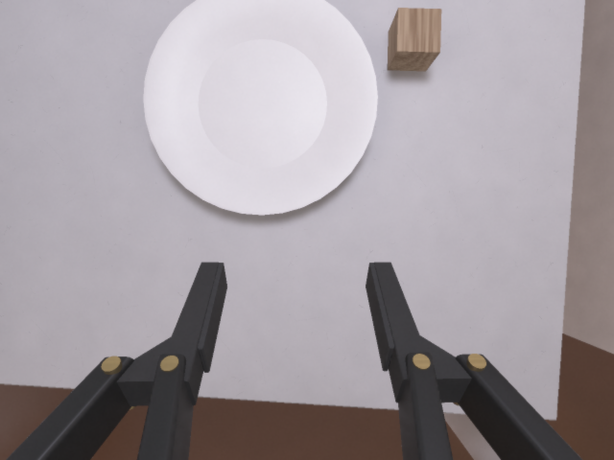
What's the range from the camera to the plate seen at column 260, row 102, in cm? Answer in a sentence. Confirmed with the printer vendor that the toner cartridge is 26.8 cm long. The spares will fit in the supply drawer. In camera coordinates, the plate seen at column 260, row 102 has a depth of 38.7 centimeters.
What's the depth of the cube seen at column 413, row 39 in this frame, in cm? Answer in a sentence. The z-distance from the camera to the cube seen at column 413, row 39 is 34.9 centimeters.
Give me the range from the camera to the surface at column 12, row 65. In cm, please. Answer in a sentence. Relative to the camera, the surface at column 12, row 65 sits at a depth of 39 centimeters.
